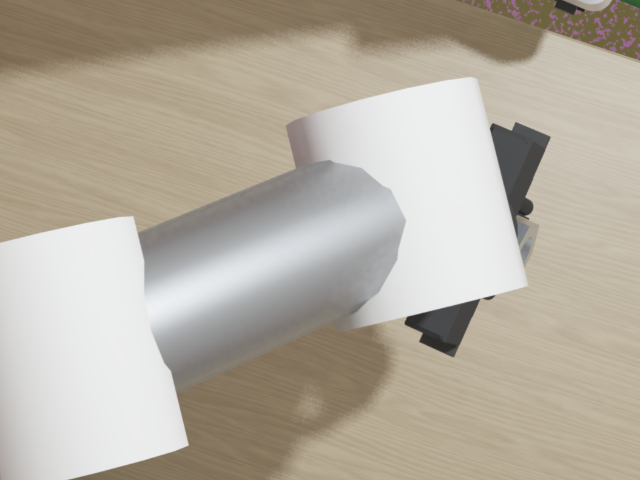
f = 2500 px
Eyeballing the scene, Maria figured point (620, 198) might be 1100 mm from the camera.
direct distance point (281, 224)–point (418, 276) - 75 mm
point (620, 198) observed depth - 1761 mm
